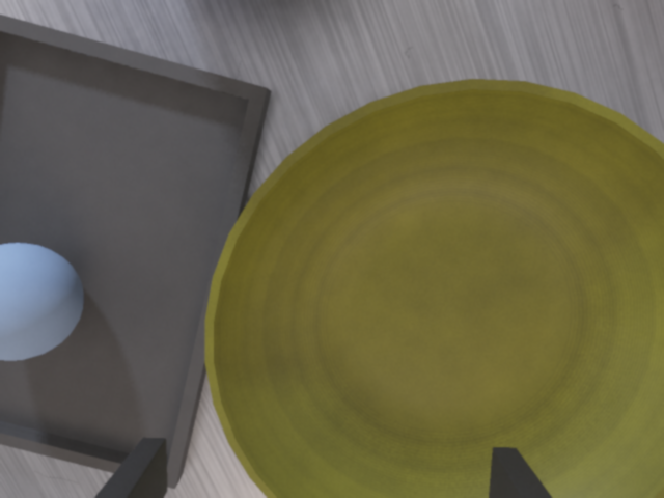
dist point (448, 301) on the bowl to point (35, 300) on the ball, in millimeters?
147 millimetres
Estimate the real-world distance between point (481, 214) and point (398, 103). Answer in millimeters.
61 millimetres
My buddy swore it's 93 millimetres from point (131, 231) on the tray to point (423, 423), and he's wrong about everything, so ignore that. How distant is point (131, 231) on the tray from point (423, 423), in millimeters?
142 millimetres
